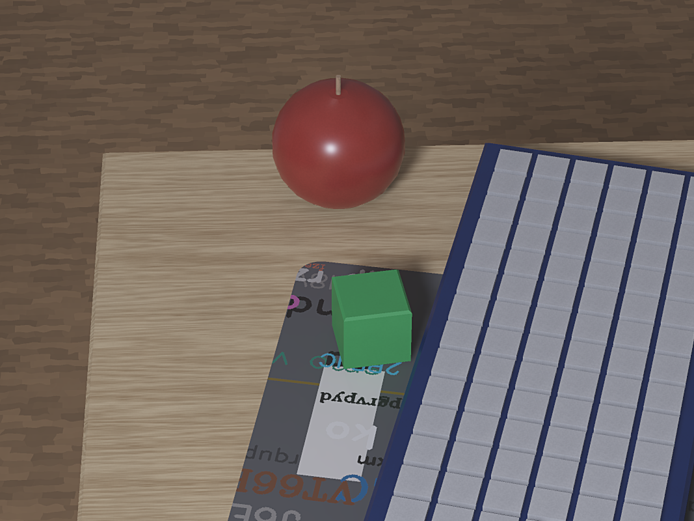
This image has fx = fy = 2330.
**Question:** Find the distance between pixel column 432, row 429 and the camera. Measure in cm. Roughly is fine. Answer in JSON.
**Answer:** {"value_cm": 101}

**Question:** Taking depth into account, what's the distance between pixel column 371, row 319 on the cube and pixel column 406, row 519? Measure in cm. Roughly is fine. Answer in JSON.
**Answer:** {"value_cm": 11}

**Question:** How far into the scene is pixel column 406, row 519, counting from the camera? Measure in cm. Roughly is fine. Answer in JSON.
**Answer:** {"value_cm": 97}

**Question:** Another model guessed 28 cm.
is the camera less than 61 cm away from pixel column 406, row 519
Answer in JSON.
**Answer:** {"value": false}

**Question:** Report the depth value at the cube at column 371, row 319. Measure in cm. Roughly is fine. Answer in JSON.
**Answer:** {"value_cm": 104}

